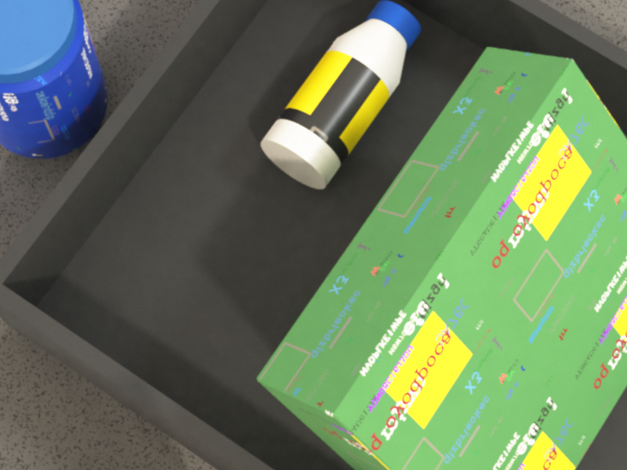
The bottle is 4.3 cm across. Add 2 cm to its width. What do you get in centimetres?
6.3 cm
